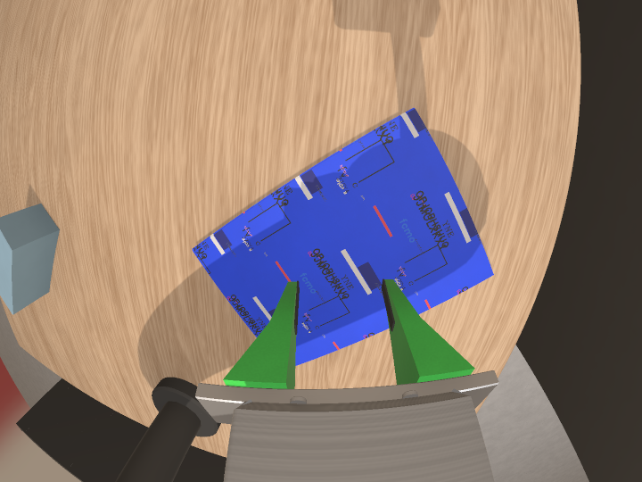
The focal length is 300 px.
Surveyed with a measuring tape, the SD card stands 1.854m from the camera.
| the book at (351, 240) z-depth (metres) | 0.194 |
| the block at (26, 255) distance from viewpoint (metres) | 0.205 |
